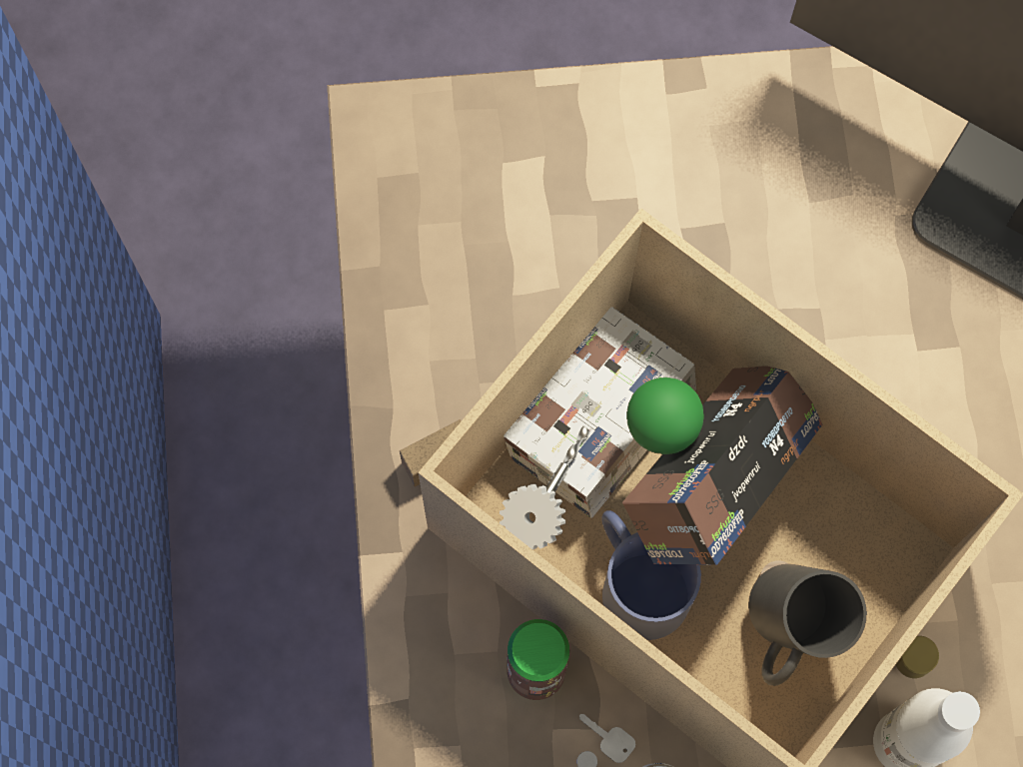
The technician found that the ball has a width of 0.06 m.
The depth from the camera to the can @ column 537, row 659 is 1.62 m.
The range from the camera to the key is 1.72 m.
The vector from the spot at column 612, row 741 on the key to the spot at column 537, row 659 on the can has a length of 0.15 m.
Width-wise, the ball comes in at 0.06 m.
